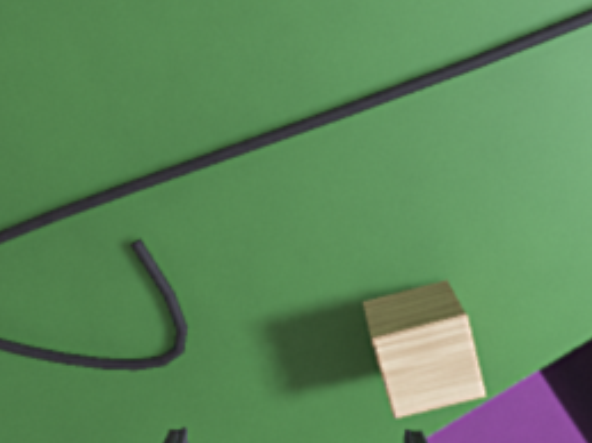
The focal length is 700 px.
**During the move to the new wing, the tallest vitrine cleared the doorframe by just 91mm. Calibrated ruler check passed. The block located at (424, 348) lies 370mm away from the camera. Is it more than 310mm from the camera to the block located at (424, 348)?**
yes

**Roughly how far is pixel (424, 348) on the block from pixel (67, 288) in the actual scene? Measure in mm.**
about 211mm

